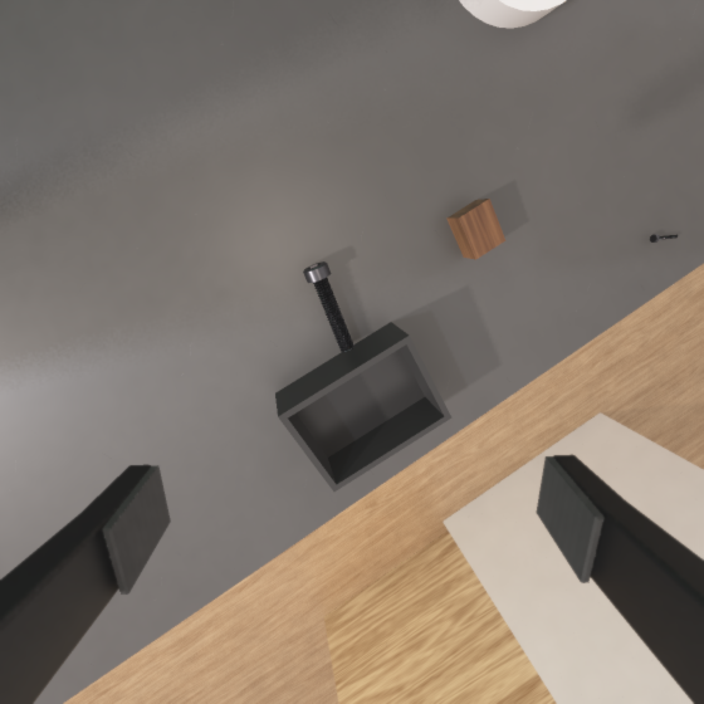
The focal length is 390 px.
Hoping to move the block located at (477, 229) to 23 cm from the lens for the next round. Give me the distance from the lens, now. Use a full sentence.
The range from the camera to the block located at (477, 229) is 29.2 cm.

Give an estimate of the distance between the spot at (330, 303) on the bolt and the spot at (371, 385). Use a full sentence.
From the spot at (330, 303) on the bolt to the spot at (371, 385) it is 8.2 cm.

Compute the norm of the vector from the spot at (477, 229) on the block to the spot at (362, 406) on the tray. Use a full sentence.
From the spot at (477, 229) on the block to the spot at (362, 406) on the tray it is 16.6 cm.

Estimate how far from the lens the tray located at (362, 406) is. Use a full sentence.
The distance between the lens and the tray located at (362, 406) is 33.4 cm.

